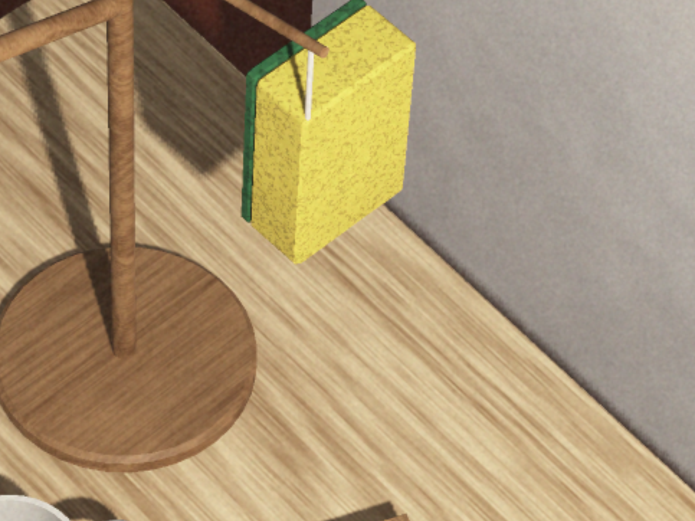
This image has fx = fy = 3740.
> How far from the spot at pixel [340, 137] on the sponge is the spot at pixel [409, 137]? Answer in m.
0.66m
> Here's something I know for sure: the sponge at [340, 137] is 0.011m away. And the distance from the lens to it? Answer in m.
That 0.011m doesn't fit this picture. I'd estimate 1.67m.
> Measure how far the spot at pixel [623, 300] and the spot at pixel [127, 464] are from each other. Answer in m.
0.44m
